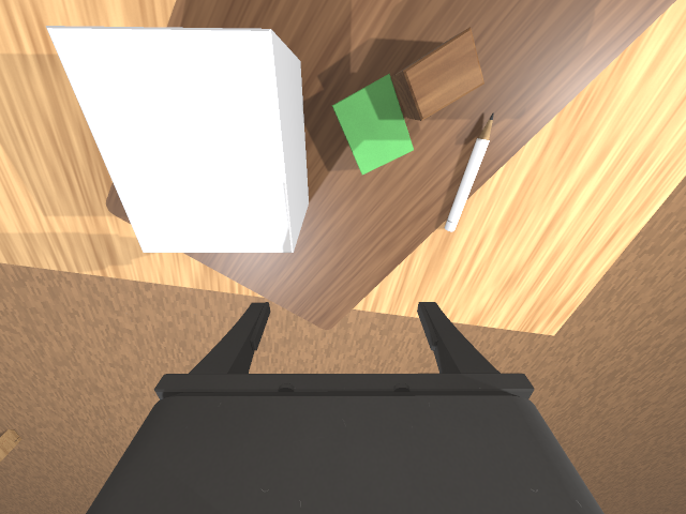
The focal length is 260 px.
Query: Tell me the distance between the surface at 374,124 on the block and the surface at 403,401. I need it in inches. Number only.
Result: 6.3
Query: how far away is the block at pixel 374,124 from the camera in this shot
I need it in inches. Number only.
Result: 6.7
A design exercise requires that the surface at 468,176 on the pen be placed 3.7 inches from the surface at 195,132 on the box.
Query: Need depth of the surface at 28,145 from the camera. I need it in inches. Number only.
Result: 7.6
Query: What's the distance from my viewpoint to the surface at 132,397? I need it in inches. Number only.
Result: 64.1
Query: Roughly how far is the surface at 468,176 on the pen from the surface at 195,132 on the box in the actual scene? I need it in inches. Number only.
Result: 7.2
